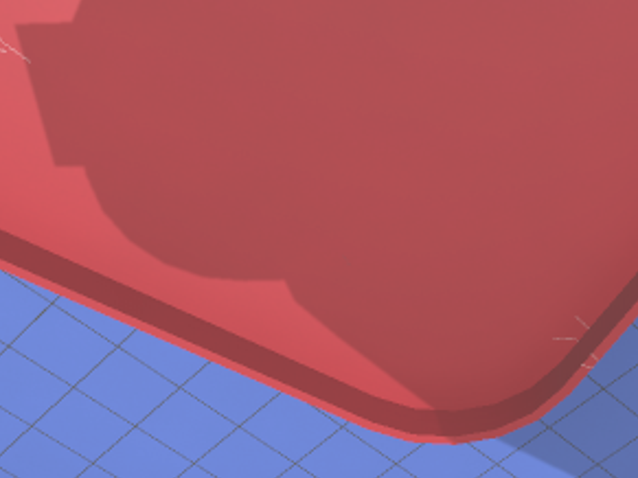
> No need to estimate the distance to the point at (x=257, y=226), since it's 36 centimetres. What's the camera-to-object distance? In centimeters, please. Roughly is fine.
36 centimetres
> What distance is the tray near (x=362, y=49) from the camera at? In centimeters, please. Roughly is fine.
33 centimetres
